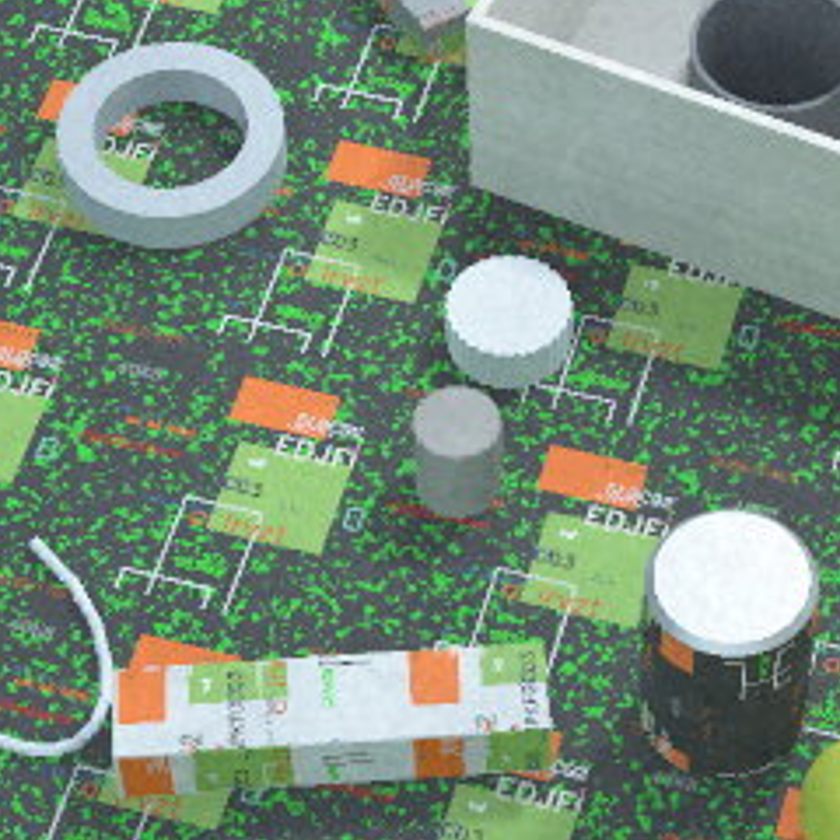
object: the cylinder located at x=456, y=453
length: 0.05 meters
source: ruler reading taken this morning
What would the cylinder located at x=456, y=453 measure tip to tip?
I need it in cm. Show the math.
Real span = 5.0 cm (your figure)
So the length is 5.0 cm.
